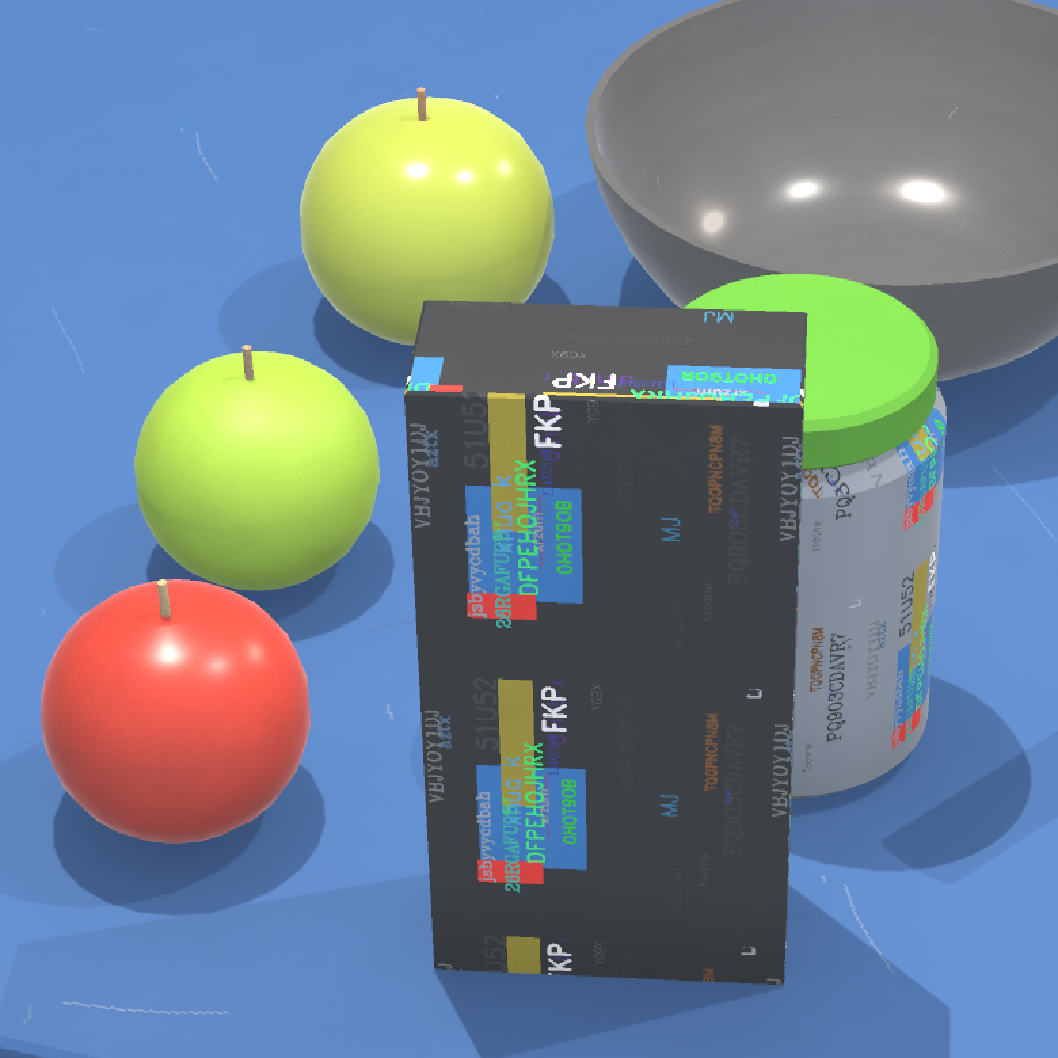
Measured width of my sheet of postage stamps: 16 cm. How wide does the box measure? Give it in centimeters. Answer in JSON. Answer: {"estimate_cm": 8.8}
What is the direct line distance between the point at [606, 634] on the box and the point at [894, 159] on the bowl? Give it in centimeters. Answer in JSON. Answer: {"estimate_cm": 39.1}
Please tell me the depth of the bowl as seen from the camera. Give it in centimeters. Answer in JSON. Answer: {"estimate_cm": 114.4}
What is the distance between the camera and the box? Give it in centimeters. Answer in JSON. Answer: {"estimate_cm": 79.7}
